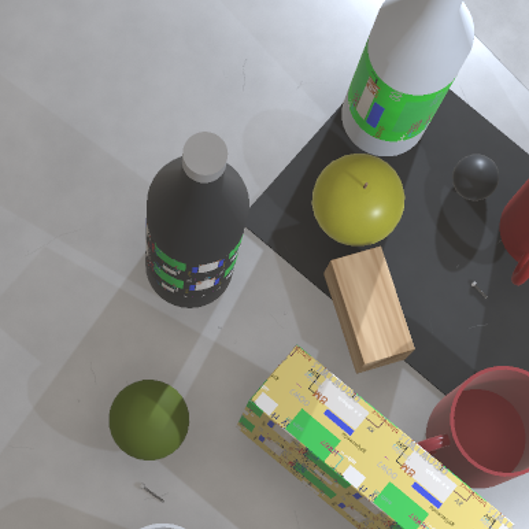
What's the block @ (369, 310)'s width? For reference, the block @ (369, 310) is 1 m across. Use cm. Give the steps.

1 m can't be right, so I'll go by the picture.
Depth ≈ 123.0 cm
Opposite edges: (338, 319), (398, 299)
Span in the image = √((398 − 338)² + (319 − 299)²) = 63 px
Focal length ≈ 1470 px
Actual span = depth × span in the image ÷ focal length = 123.0 × 63 ÷ 1470 = 5.3 cm
